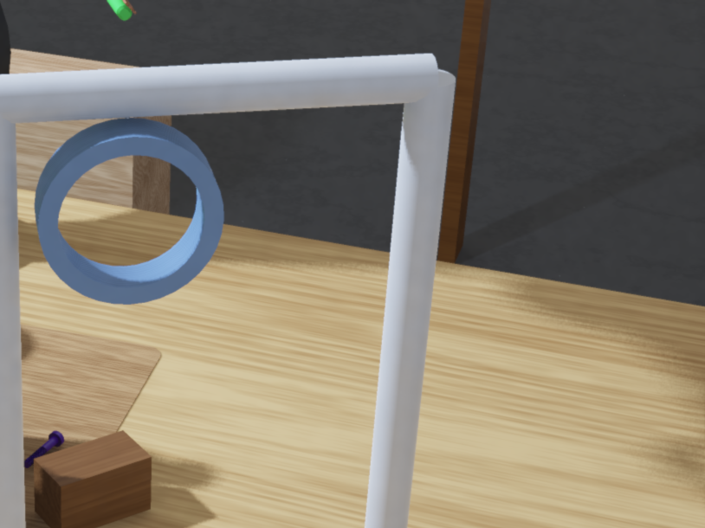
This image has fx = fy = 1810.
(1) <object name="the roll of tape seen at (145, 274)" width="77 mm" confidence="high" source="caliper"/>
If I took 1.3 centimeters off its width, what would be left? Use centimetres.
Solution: 6.4 centimeters
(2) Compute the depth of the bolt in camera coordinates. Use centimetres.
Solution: Around 105.7 centimeters
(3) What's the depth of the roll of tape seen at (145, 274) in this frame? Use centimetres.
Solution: Around 78 centimeters
